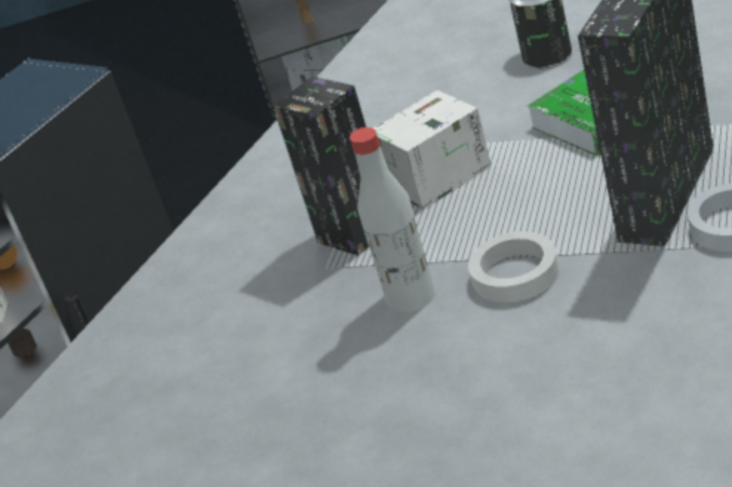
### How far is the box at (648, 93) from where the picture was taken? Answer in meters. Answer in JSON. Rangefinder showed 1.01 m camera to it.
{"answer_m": 1.01}

